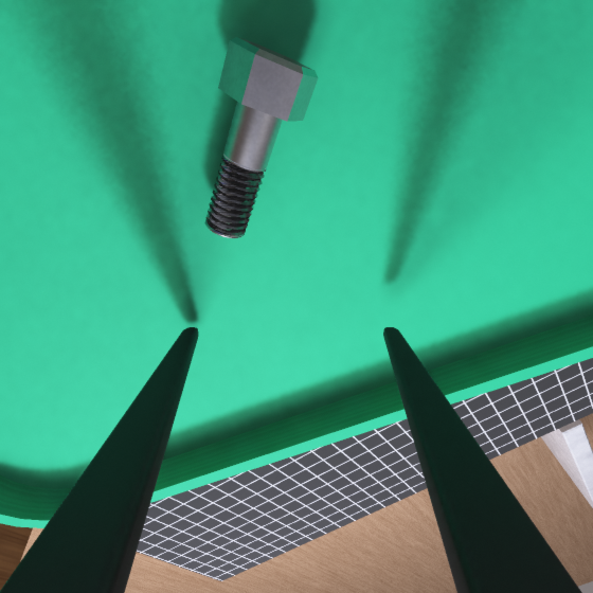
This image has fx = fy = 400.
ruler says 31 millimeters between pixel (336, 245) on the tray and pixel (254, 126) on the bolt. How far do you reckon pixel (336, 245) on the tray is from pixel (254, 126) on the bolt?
31 millimeters.
